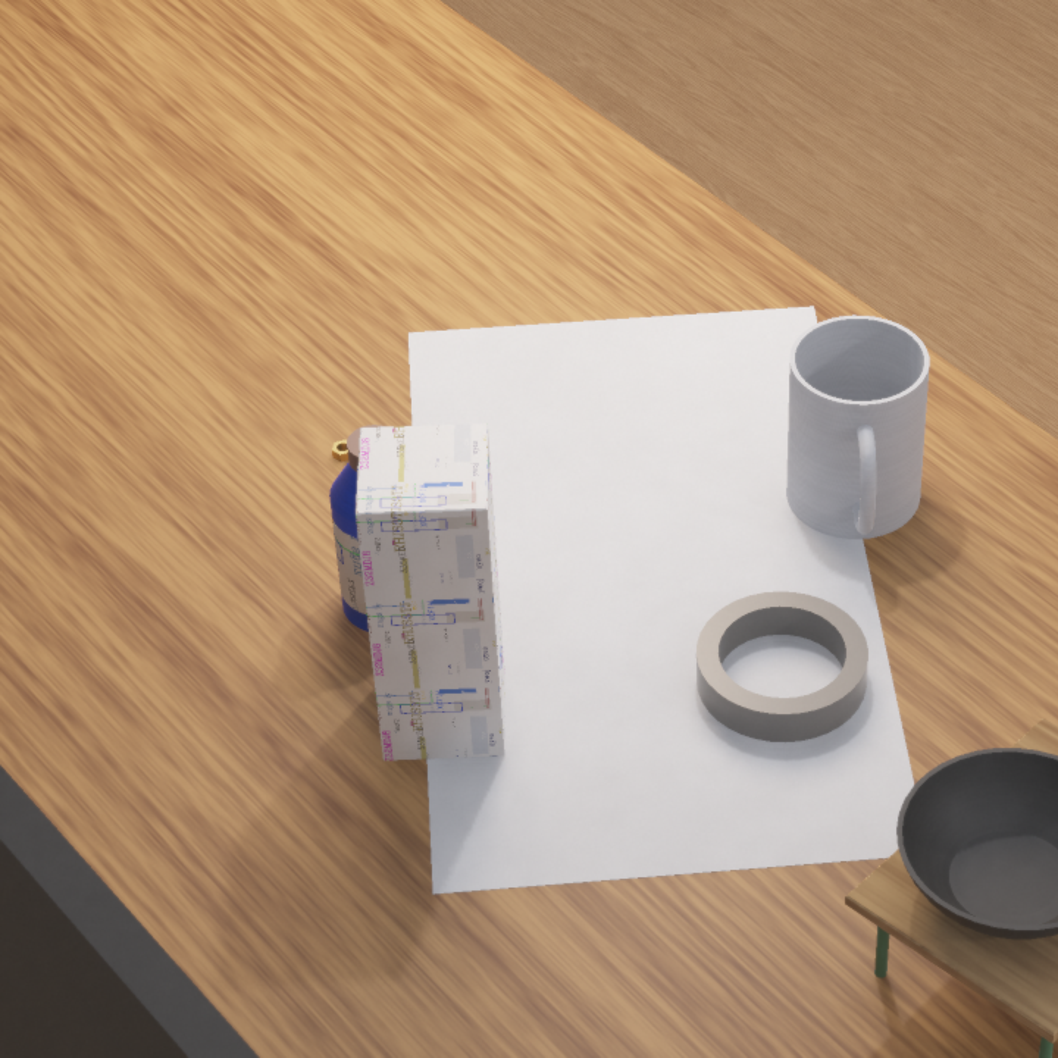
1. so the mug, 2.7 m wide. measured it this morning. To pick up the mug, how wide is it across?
It looks closer to 0.08 m, so I'd double-check that 2.7 m.
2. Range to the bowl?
1.53 m.
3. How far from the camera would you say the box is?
1.58 m.
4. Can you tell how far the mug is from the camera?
1.75 m.
